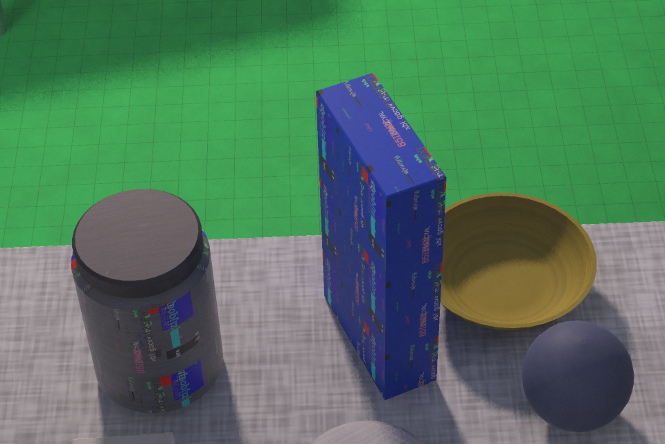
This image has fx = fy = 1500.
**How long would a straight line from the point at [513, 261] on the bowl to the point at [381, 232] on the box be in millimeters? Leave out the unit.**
202

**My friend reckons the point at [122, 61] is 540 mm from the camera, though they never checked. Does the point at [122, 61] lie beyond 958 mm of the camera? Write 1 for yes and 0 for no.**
1

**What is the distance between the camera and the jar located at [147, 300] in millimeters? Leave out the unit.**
850

